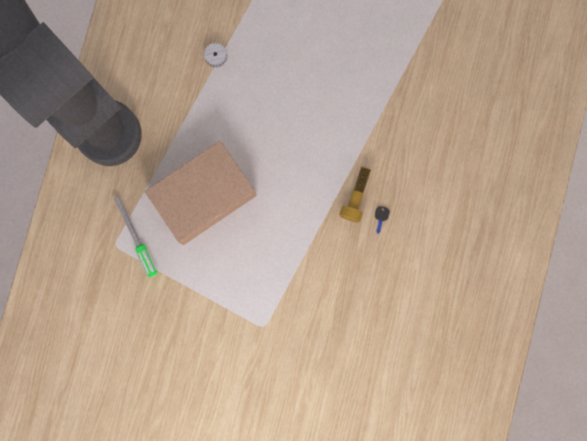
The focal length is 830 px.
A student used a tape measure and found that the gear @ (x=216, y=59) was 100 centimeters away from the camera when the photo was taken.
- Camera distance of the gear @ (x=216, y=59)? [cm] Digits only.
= 100
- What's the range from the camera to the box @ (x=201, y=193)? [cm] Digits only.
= 95.1
